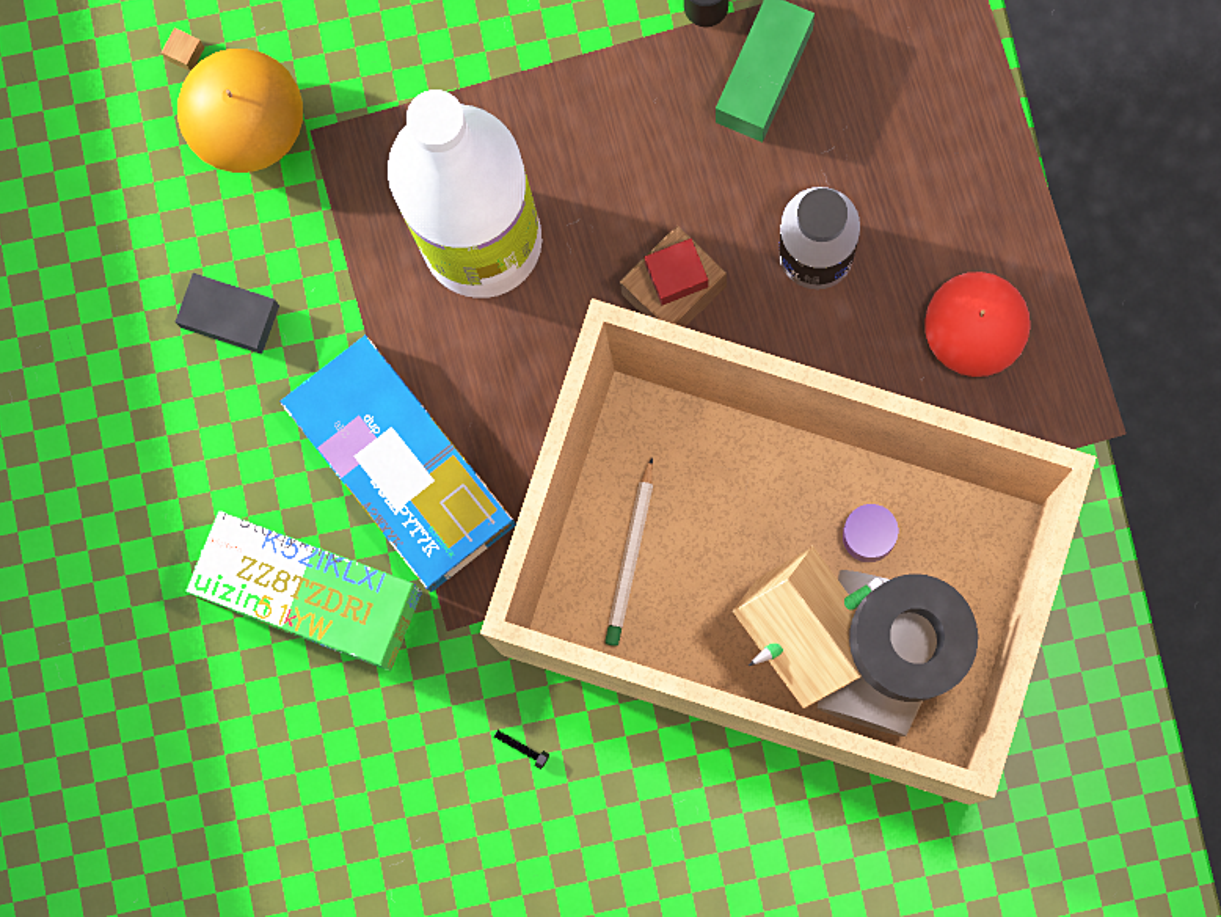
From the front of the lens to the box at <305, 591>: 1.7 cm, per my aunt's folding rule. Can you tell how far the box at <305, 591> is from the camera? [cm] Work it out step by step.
1.7 cm can't be right, so I'll go by the picture.
Physical size ≈ 5.2 cm
Opposite edges: (288, 631), (319, 549)
Size in the image = √((319 − 288)² + (631 − 549)²) = 88 px
Focal length ≈ 2900 px
Depth = focal length × physical size / size in the image = 2900 × 5.2 / 88 = 171.4 cm
